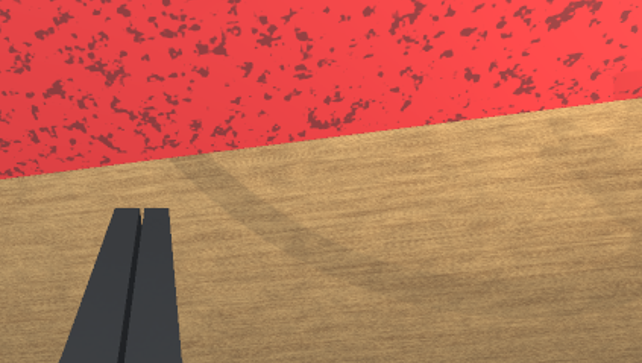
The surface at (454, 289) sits 1809mm from the camera.
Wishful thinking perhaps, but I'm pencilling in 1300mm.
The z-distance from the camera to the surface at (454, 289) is 1809mm.
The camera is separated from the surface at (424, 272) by 1729mm.
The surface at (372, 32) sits 416mm from the camera.
